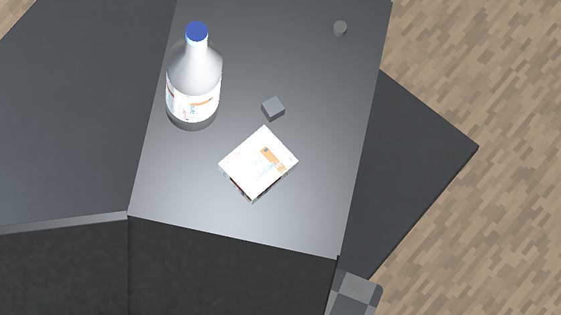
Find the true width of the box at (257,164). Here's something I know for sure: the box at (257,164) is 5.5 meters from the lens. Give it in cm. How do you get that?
Depth = 550.0 cm (from the question)
Edge pixels: (233, 185), (282, 144)
Size in pixels = √((282 − 233)² + (185 − 144)²) = 64 px
Focal length ≈ 2790 px
Actual size = depth × size in pixels ÷ focal length = 550.0 × 64 ÷ 2790 = 12.6 cm
